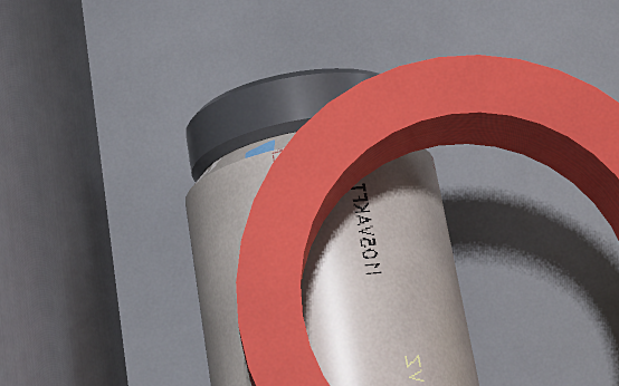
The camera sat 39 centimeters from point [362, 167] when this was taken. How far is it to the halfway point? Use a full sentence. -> That would be 19.5 centimeters.
